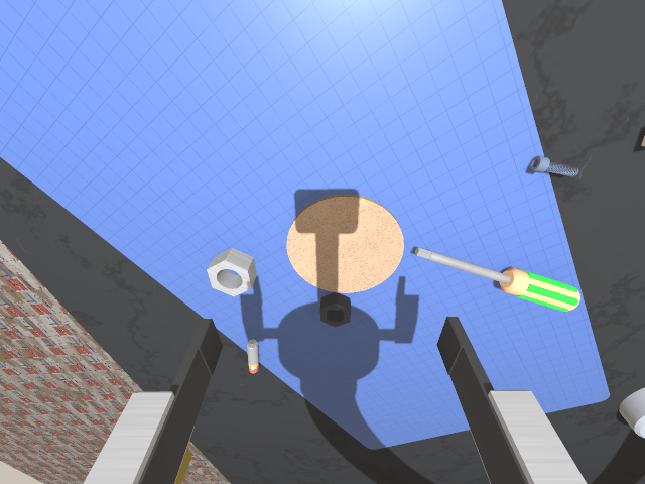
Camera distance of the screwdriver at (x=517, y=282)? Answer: 200 mm or so.
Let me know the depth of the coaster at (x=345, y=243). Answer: Estimated at 207 mm.
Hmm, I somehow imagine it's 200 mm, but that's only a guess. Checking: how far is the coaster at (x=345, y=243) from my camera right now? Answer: It's about 207 mm away.
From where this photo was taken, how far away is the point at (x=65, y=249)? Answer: It's roughly 235 mm from the lens.
